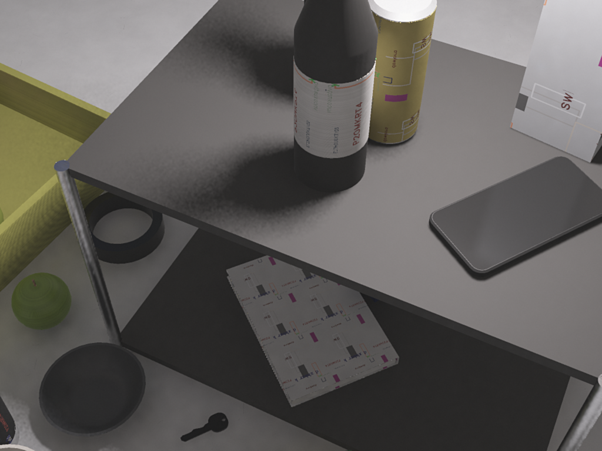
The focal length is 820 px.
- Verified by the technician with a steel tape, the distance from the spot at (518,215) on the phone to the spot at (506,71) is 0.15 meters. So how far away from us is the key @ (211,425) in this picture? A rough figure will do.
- ~0.68 meters
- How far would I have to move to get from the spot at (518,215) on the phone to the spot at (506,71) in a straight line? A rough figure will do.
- 0.15 meters
